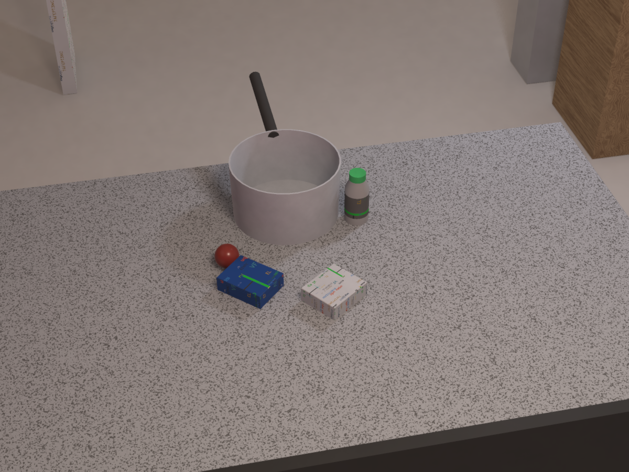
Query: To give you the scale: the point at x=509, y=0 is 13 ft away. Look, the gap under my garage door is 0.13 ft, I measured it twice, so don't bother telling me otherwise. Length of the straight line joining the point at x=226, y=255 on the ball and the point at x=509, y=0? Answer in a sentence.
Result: I get 8 ft.
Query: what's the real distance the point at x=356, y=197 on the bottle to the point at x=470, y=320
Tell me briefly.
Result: 1 ft
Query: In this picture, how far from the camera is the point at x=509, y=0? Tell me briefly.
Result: 13 ft from the camera.
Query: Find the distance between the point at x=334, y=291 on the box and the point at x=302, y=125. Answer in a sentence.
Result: I get 5 ft.
